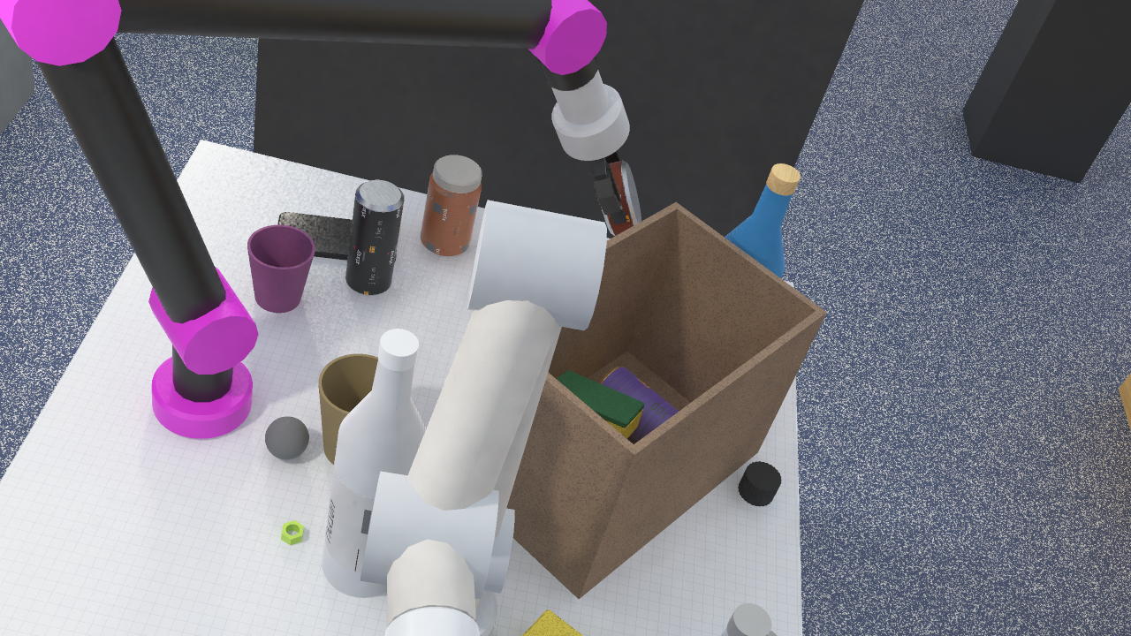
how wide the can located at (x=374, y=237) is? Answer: About 0.05 metres
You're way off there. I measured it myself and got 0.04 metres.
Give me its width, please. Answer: 0.04 metres
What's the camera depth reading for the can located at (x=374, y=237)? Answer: About 1.09 metres
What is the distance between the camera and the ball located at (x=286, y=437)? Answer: About 0.969 metres
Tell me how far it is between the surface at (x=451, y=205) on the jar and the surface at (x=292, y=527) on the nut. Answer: About 0.352 metres
